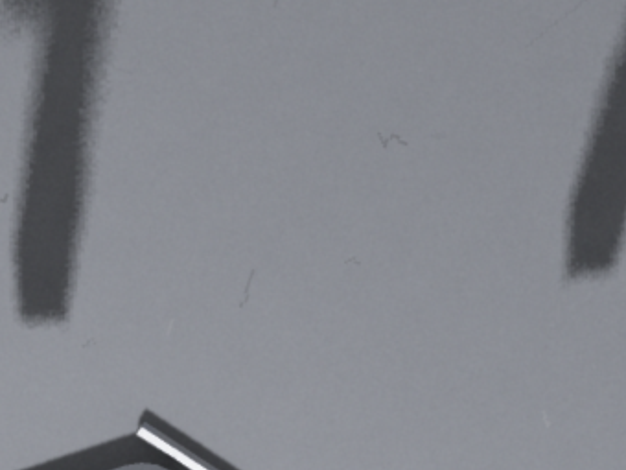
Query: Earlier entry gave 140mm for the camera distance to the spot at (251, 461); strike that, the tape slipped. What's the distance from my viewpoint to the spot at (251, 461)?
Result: 168mm
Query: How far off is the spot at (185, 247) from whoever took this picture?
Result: 161mm
